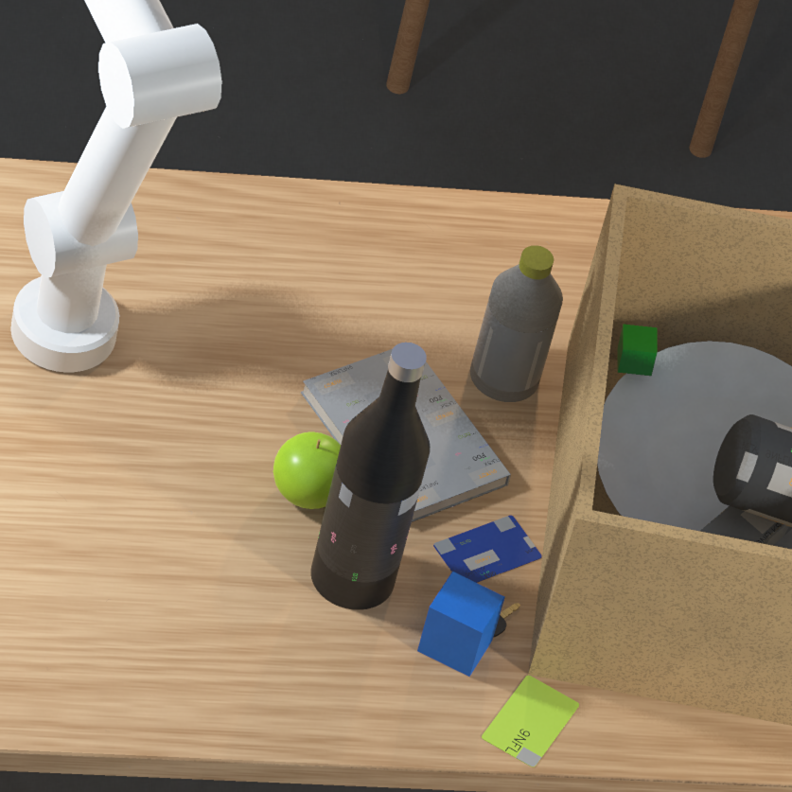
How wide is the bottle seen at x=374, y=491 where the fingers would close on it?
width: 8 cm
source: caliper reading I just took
8 cm.
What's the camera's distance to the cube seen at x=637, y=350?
441 cm.
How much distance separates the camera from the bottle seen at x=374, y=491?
416 cm.
